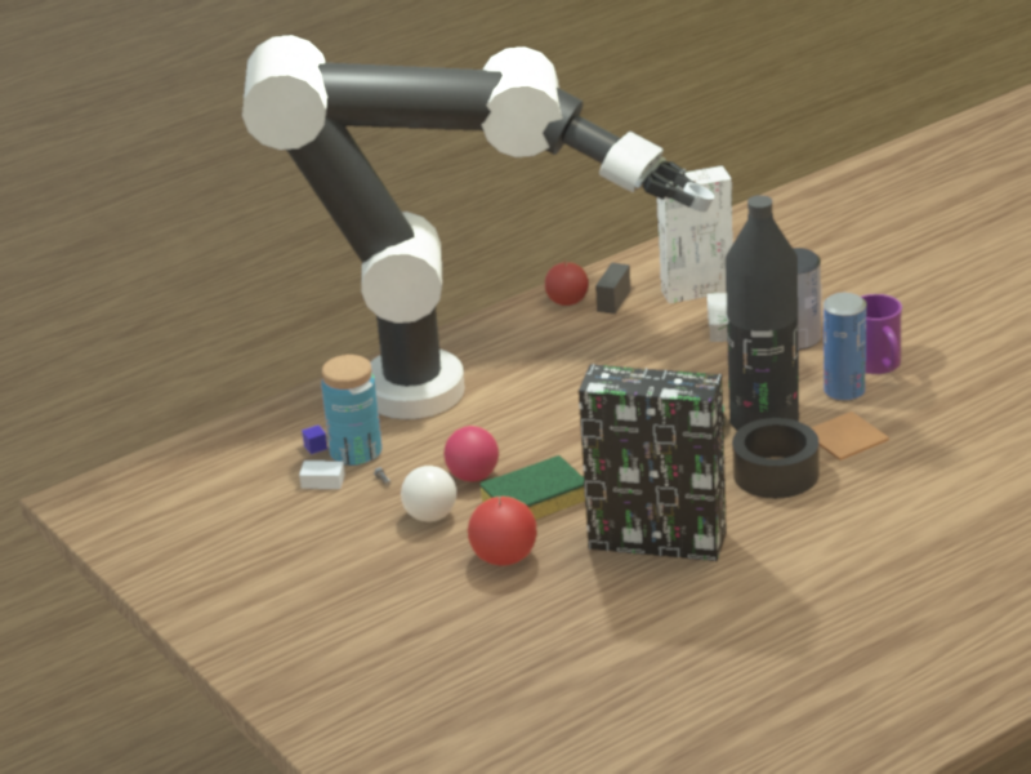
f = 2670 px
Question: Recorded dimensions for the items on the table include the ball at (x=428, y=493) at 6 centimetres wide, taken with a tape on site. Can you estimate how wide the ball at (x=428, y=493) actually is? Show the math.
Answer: Physical size = 6.0 cm (from the question)
So the width is 6.0 cm.
